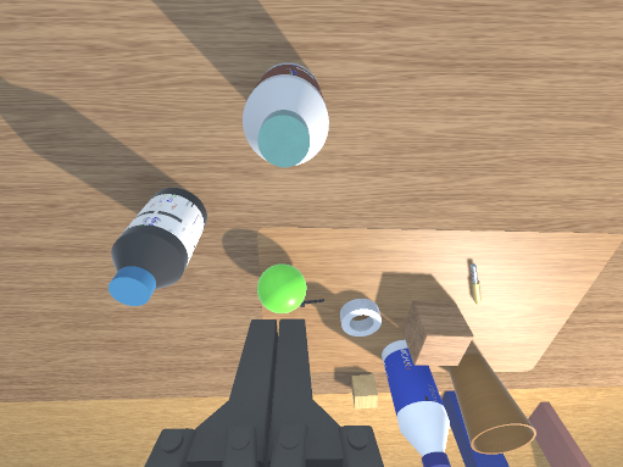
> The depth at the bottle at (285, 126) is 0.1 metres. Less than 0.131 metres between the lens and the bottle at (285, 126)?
Yep
